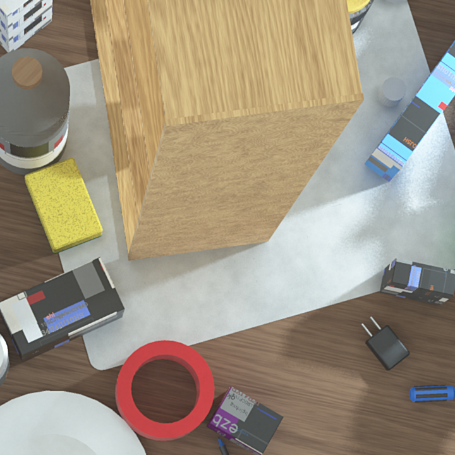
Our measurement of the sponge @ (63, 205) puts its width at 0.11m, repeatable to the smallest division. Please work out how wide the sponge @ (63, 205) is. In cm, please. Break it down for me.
Physical span = 11.0 cm (your figure)
There's nothing to calculate: the width is 11.0 cm.
